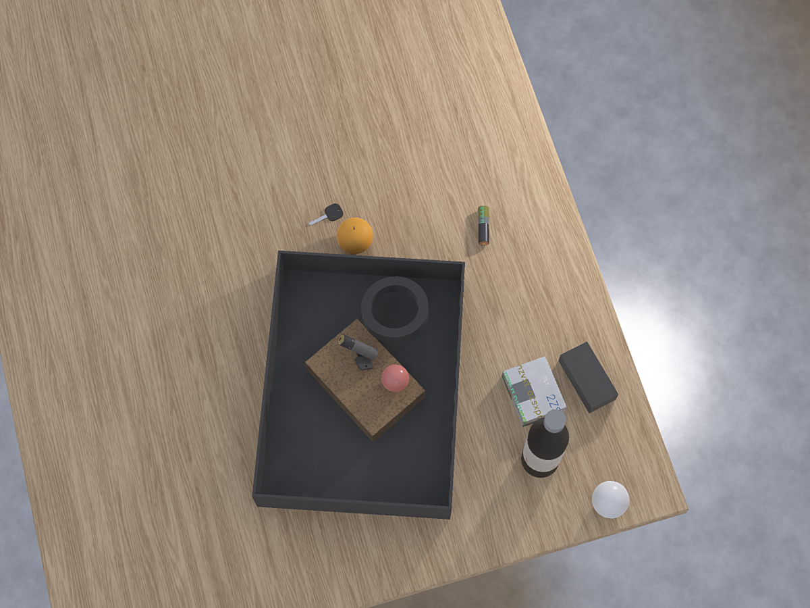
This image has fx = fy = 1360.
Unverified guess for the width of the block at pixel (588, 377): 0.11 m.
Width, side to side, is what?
~0.06 m
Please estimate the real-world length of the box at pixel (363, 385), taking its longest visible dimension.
~0.17 m
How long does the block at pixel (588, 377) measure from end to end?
~0.1 m
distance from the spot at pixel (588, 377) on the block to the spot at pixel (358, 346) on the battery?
~0.37 m
